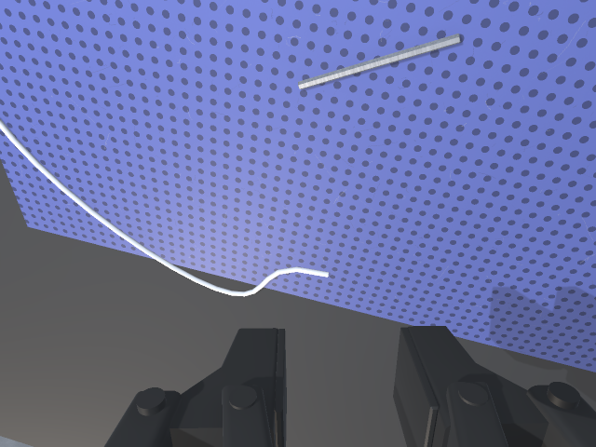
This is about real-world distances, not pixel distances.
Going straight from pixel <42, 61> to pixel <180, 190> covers 115 millimetres.
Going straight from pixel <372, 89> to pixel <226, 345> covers 304 millimetres.
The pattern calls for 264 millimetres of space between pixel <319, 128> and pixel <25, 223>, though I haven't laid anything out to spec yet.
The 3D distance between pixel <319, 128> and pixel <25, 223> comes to 285 millimetres.
